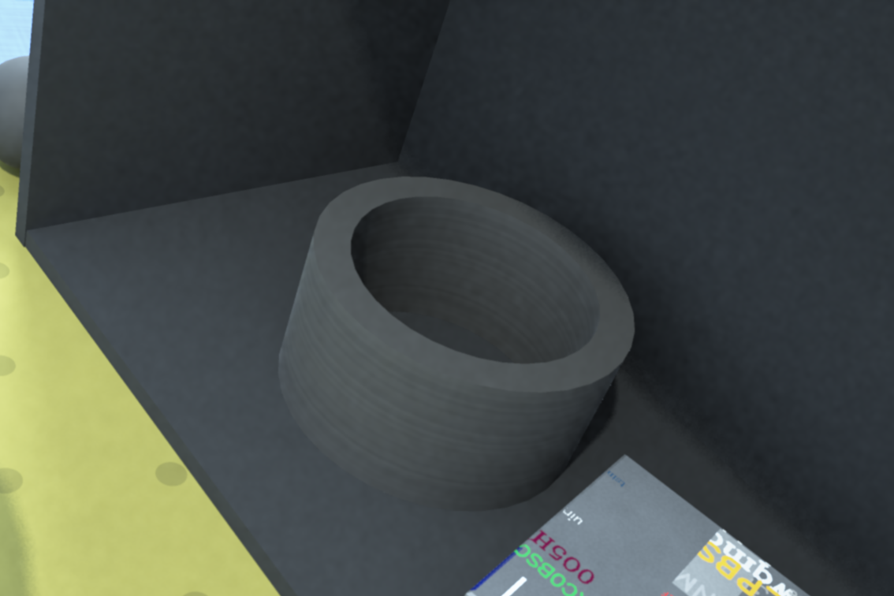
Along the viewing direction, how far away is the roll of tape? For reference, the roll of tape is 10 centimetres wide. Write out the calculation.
Real size ≈ 10.0 cm, as given
Edges: (295, 299), (605, 392)
Size in pixels = √((605 − 295)² + (392 − 299)²) = 324 px
Focal length ≈ 1100 px
Depth = focal length × real size ÷ size in pixels = 1100 × 10.0 ÷ 324 = 34.0 cm
